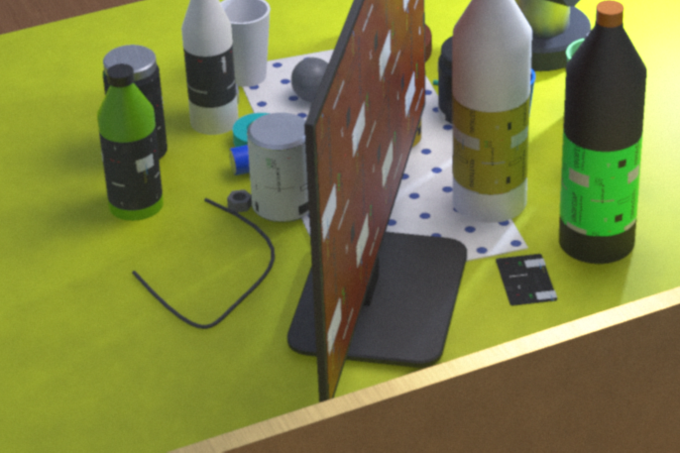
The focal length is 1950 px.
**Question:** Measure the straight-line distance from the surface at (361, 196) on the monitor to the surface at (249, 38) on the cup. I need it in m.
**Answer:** Approximately 0.56 m.

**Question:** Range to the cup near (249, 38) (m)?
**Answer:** Approximately 2.45 m.

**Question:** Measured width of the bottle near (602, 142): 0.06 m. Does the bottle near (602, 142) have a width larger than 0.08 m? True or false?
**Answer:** False.

